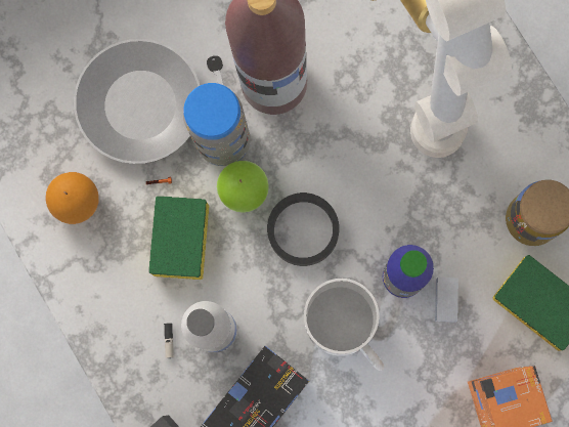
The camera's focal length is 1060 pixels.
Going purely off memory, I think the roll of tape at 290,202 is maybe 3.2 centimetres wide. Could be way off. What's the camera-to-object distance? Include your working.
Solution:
Actual span ≈ 9.0 cm
Edges: (267, 229), (338, 229)
Span in the image = 338 - 267 = 71 px
Depth = focal length × actual span / span in the image = 1060 × 9.0 / 71 = 134.4 cm
